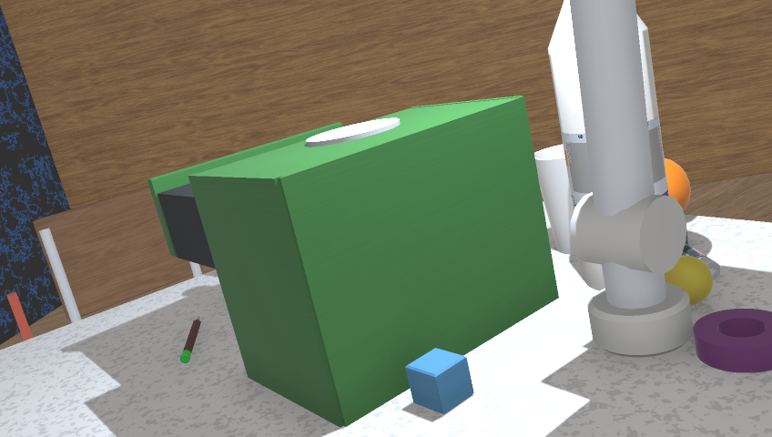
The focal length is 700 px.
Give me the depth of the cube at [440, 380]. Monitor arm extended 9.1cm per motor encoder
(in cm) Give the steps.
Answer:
True size ≈ 4.7 cm
Opposite edges: (410, 388), (469, 374)
Size in the image = √((469 − 410)² + (388 − 374)²) = 61 px
Distance from the camera = focal length × true size ÷ size in the image = 700 × 4.7 ÷ 61 = 53.9 cm
